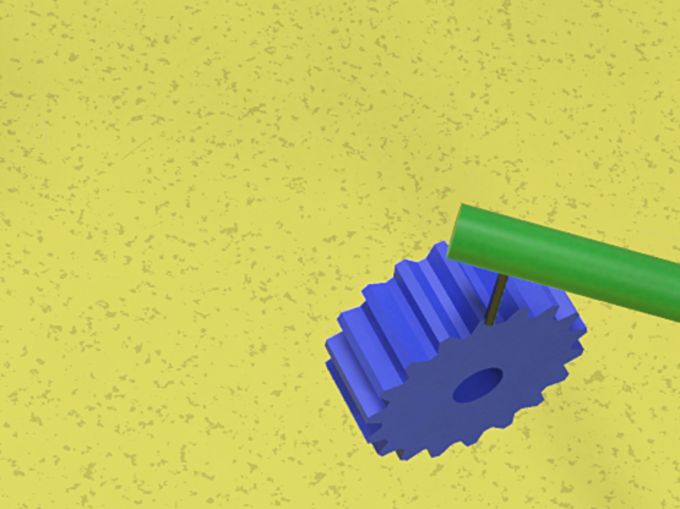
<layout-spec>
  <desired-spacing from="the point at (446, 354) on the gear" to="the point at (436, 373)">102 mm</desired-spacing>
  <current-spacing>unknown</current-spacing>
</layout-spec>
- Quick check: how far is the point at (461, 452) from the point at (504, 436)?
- The vector from the point at (461, 452) to the point at (504, 436) has a length of 12 mm.
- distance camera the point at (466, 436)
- In camera coordinates, the point at (466, 436) has a depth of 310 mm.
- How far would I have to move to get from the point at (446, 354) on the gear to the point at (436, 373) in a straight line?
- Taking depth into account, the point at (446, 354) on the gear and the point at (436, 373) are 5 mm apart.
